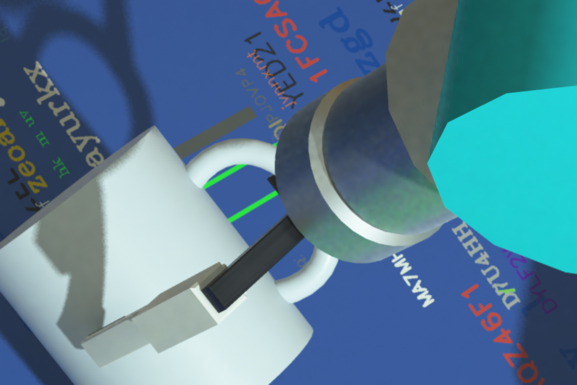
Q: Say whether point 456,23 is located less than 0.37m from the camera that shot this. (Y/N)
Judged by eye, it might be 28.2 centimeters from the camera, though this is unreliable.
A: N
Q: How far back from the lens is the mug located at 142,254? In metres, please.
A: Around 0.748m
